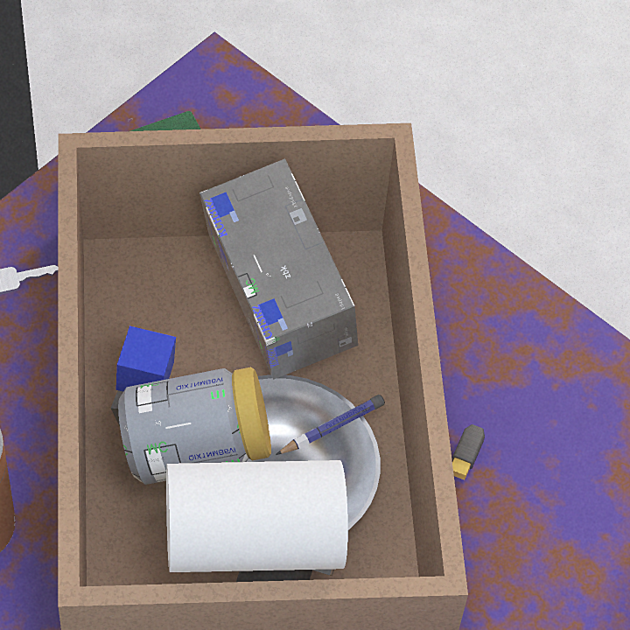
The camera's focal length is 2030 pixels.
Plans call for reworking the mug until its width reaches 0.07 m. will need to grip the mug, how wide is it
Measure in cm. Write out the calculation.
Depth ≈ 128.5 cm
Opposite edges: (256, 462), (258, 570)
Size in pixels = sqrt((258 - 256)^2 + (570 - 462)^2) = 108 px
Real size = depth * size in pixels / focal length = 128.5 * 108 / 2030 = 6.8 cm
